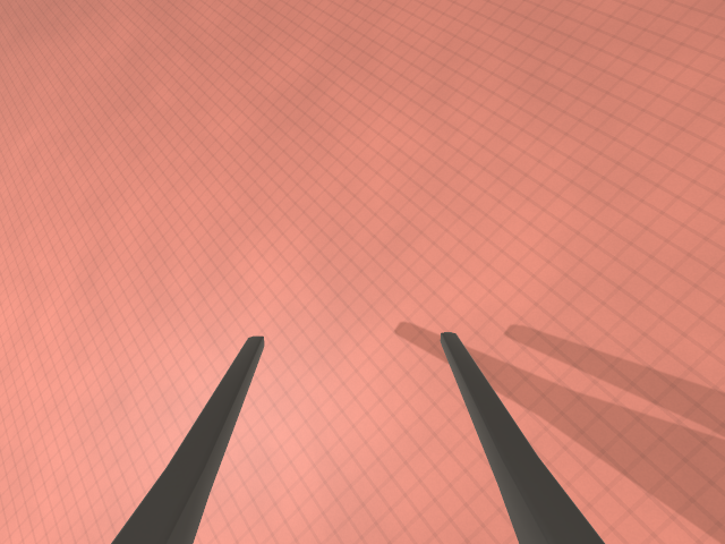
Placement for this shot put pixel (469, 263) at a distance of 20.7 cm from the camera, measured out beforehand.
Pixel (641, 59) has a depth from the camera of 20.5 cm.
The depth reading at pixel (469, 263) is 20.7 cm.
